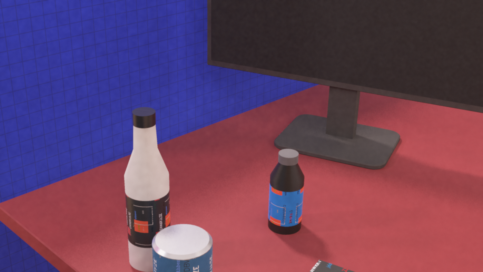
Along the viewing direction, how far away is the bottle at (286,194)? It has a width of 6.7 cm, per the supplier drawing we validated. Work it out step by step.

Real size = 6.7 cm (your figure)
Opposite edges: (269, 190), (303, 192)
Size in pixels = sqrt((303 - 269)**2 + (192 - 190)**2) = 34 px
Focal length ~ 670 px
Depth = focal length * real size / size in pixels = 670 * 6.7 / 34 = 132.0 cm
